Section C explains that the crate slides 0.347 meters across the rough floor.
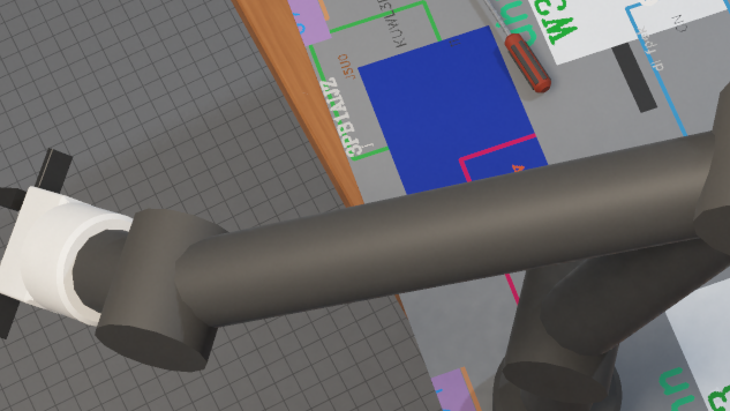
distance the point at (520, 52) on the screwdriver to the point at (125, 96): 0.957 meters
